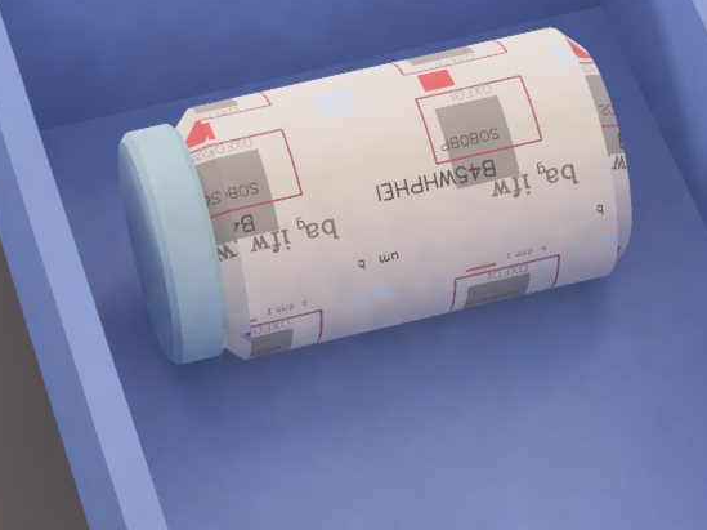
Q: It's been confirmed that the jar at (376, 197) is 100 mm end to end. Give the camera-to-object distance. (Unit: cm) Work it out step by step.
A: Actual size ~ 10.0 cm (from the question)
Endpoints: (132, 252), (620, 144)
Size in pixels = sqrt((620 - 132)**2 + (252 - 144)**2) = 500 px
Focal length ~ 4140 px
Distance = focal length * actual size / size in pixels = 4140 * 10.0 / 500 = 82.8 cm
